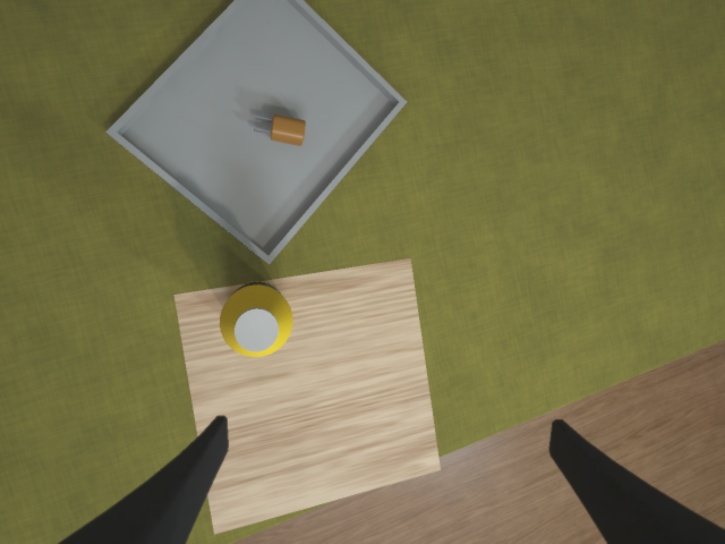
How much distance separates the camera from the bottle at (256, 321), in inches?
approx. 11.7 inches
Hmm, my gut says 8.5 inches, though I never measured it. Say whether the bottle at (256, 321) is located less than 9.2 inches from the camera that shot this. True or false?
false
